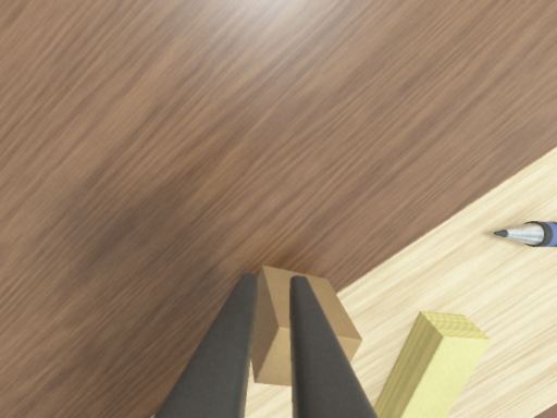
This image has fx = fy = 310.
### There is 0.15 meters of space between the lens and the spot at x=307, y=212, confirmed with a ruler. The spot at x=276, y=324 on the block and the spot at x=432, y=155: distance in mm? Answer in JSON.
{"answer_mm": 109}

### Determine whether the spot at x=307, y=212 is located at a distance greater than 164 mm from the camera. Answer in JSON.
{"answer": false}

